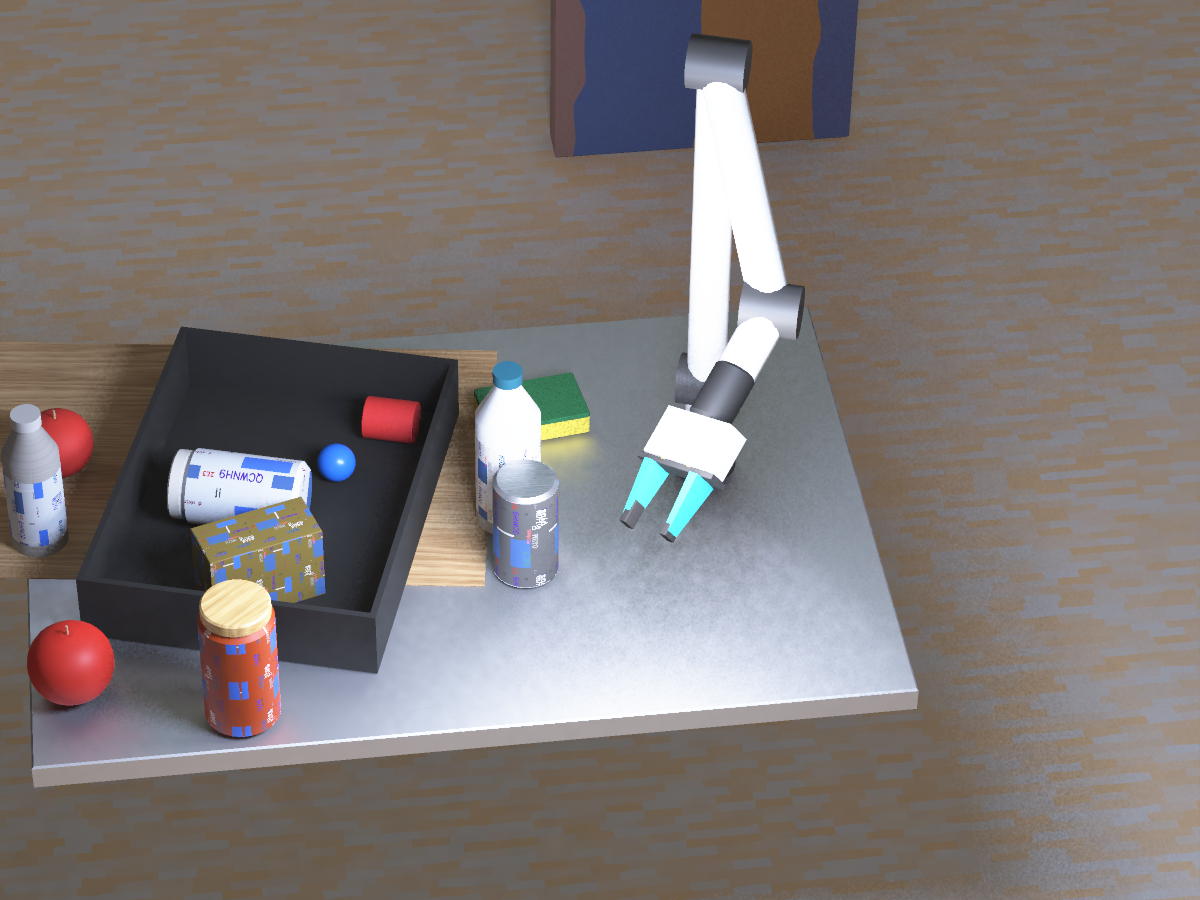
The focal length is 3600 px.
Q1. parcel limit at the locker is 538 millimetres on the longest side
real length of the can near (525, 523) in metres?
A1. 0.13

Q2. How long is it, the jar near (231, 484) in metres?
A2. 0.14

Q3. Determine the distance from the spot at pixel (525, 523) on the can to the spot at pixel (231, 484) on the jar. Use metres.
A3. 0.31

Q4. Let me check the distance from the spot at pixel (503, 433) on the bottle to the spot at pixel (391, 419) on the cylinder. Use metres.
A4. 0.2

